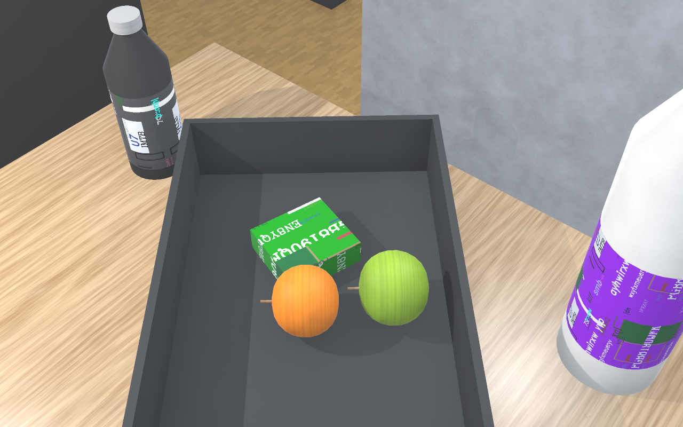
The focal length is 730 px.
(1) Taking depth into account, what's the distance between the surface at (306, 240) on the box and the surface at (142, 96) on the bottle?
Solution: 8.4 inches
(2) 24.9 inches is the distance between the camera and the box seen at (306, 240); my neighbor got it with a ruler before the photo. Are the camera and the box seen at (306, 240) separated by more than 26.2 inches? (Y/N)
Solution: N
